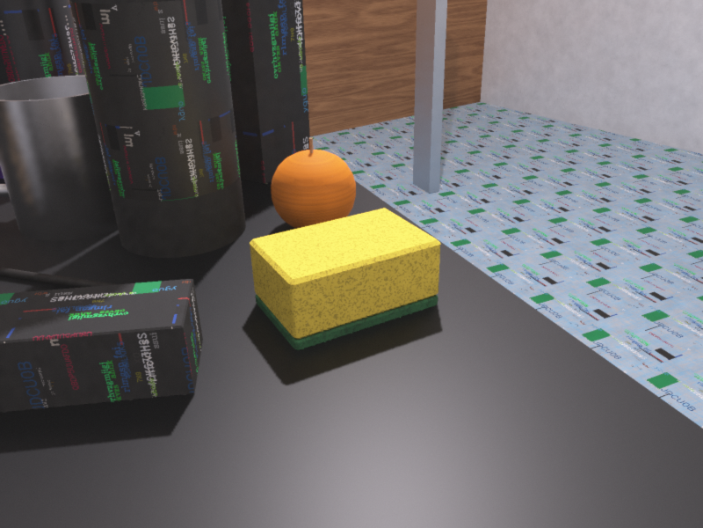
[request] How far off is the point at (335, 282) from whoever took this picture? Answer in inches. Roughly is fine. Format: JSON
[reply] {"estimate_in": 12}
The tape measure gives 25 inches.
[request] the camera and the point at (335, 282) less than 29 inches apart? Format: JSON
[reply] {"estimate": true}
